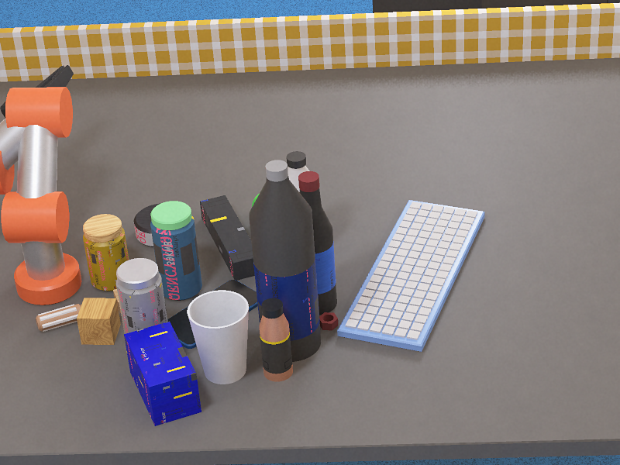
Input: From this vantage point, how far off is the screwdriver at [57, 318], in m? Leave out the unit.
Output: 2.22
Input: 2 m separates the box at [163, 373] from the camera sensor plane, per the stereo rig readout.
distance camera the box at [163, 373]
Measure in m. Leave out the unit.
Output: 2
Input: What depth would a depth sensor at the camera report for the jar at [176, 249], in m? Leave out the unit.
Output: 2.19
